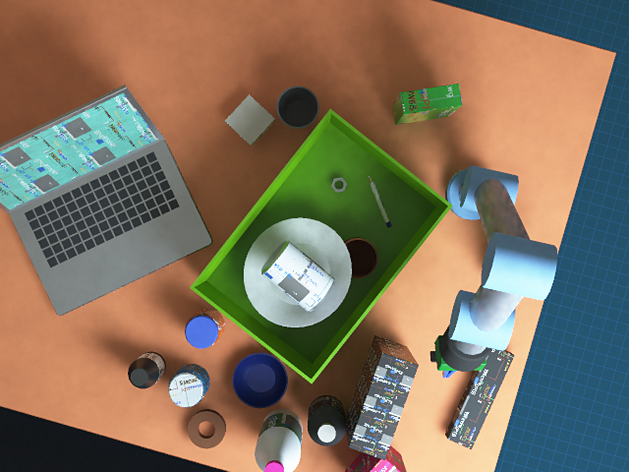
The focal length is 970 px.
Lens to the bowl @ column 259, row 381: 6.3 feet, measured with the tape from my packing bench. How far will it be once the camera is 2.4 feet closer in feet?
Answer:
3.9 feet
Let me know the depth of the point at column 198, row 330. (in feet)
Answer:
~5.9 feet
